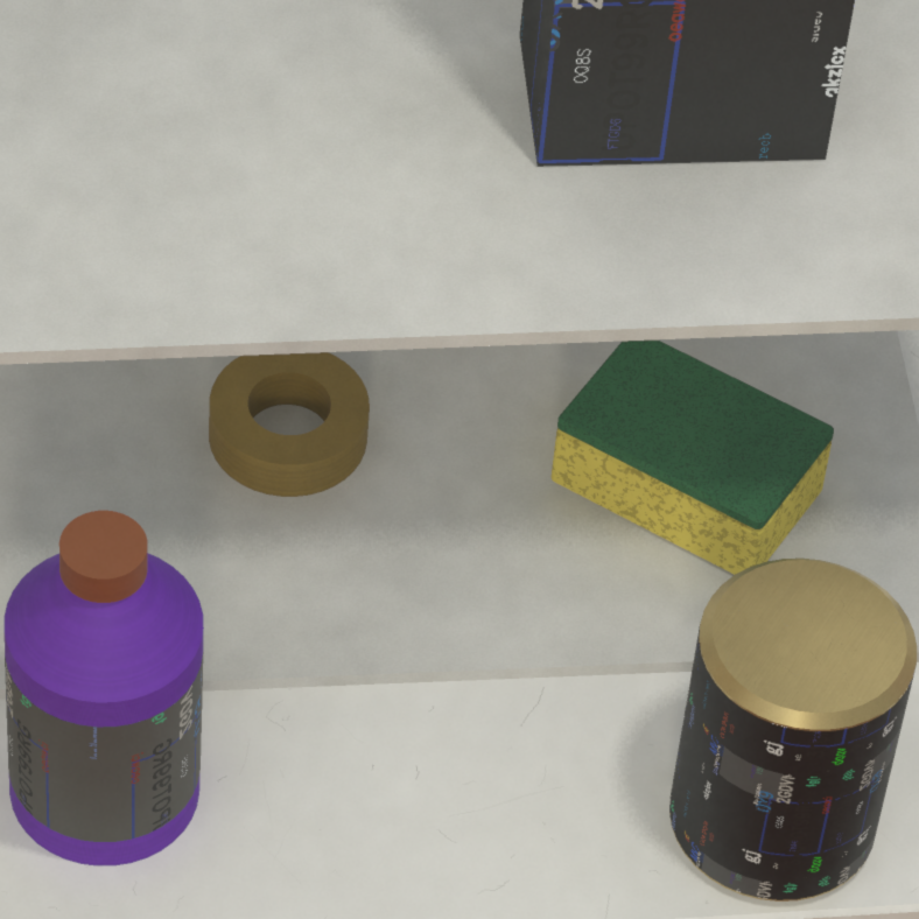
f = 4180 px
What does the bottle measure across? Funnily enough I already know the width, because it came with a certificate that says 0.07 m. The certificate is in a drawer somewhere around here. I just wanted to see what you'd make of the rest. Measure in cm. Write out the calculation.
Physical size ≈ 7.0 cm (given)
There's nothing to calculate: the width is 7.0 cm.
